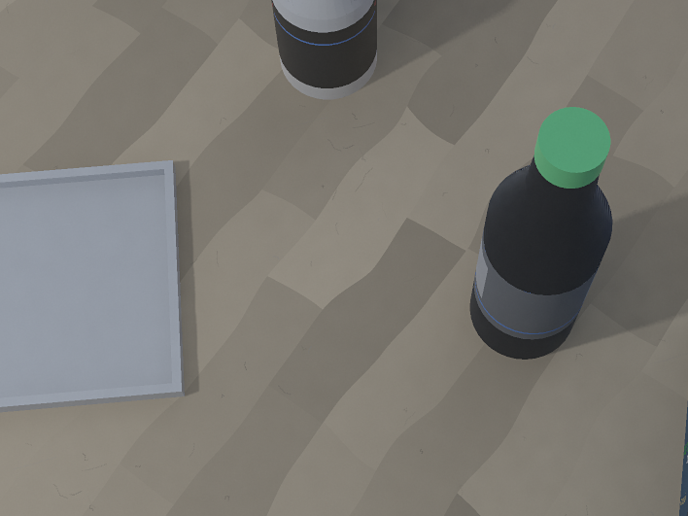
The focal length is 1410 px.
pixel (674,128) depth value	83 centimeters
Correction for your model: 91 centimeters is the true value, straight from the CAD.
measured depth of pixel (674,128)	91 centimeters
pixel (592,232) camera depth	70 centimeters
